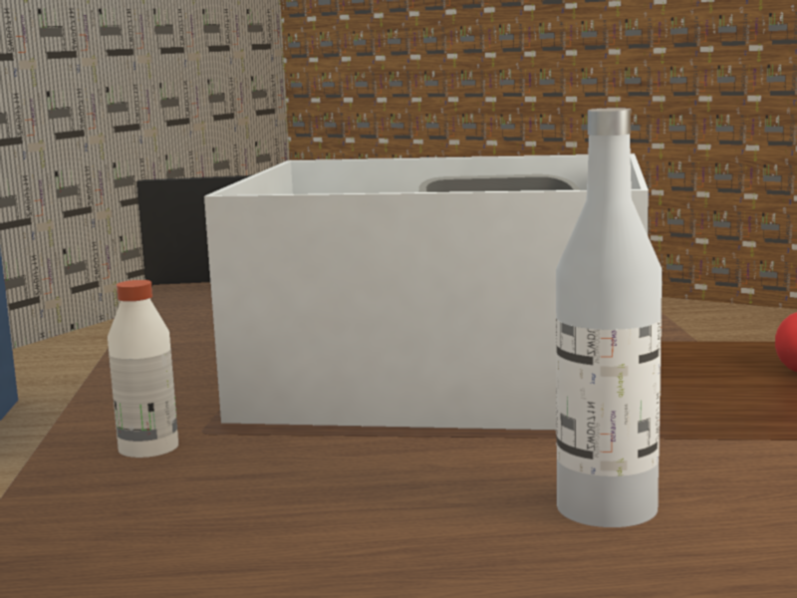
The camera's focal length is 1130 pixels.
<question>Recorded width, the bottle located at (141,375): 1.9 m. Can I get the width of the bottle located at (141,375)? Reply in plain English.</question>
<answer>It looks closer to 0.053 m, so I'd double-check that 1.9 m.</answer>
